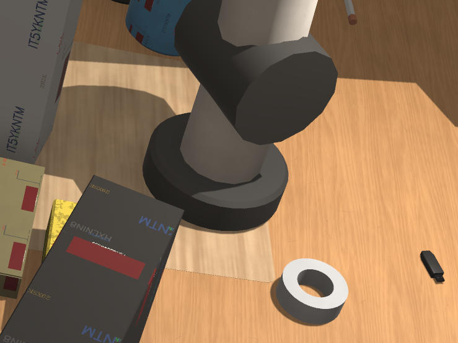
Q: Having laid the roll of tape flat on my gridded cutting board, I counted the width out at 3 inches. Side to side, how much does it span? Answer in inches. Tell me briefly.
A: The span of the roll of tape from edge to edge is 3 inches.
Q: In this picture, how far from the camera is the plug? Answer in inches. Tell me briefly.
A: The plug is at a depth of 61 inches.
